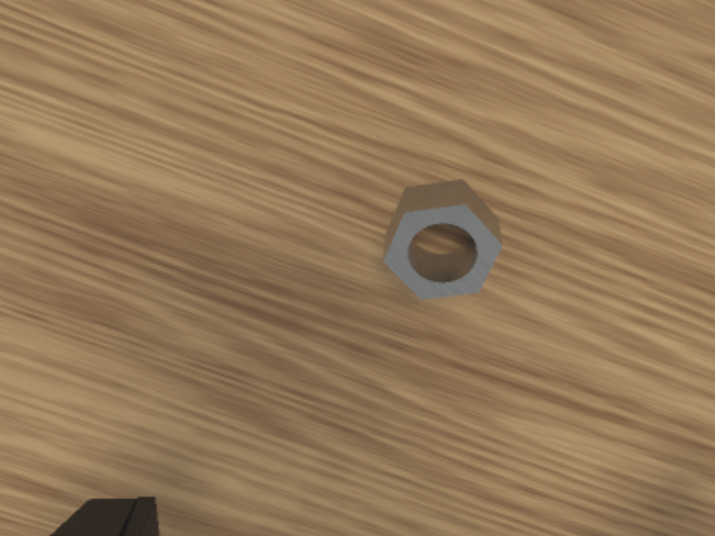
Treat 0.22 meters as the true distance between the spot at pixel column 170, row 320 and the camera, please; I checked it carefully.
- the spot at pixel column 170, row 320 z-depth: 0.22 meters.
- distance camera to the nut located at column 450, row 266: 0.2 meters.
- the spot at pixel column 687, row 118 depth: 0.19 meters.
